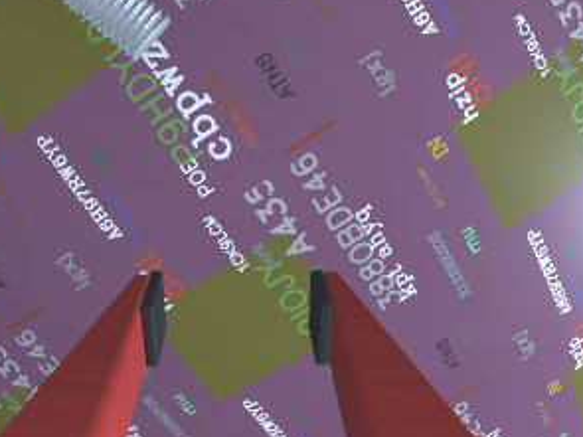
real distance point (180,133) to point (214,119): 0.014 m
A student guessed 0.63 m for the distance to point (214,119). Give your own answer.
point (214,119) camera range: 0.214 m
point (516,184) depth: 0.232 m
